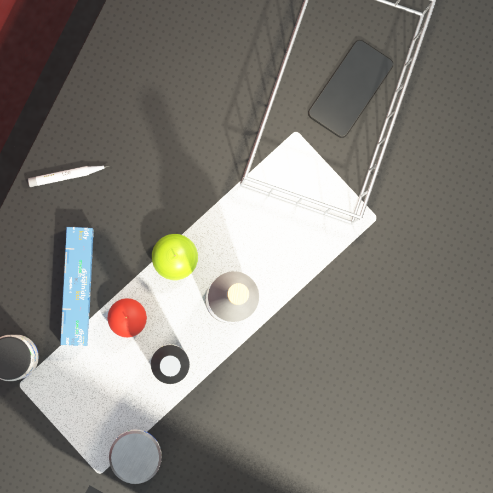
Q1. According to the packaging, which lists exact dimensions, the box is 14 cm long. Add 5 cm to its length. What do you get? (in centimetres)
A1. 19 cm.

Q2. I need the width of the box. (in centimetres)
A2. 3 cm.

